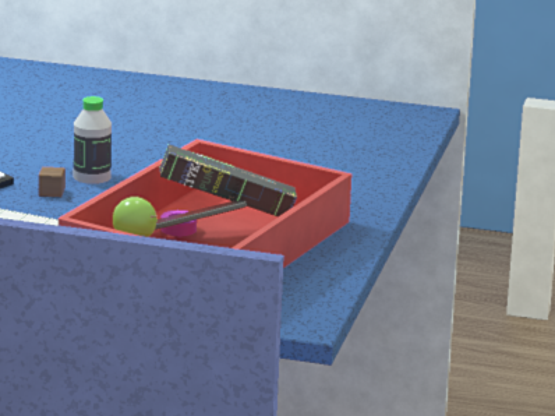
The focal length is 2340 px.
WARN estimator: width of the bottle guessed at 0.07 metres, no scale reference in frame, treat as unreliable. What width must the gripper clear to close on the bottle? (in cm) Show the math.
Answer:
Depth ≈ 352.4 cm
Endpoints: (74, 140), (110, 140)
Apparent size = 110 - 74 = 36 px
Real size = depth * apparent size / focal length = 352.4 * 36 / 2340 = 5.4 cm
